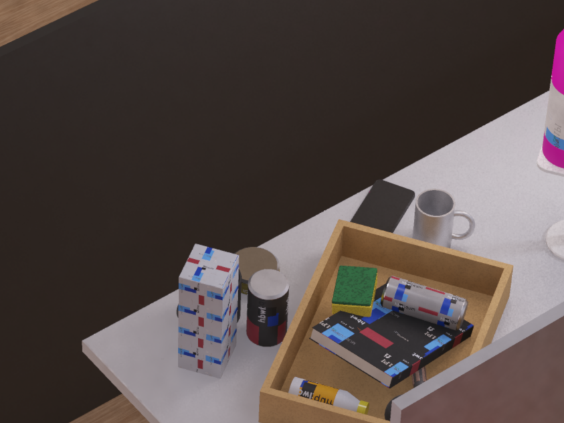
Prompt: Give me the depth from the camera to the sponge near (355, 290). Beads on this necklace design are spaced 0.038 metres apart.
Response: Around 4.78 metres.

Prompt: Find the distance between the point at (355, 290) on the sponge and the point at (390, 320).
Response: Around 0.08 metres.

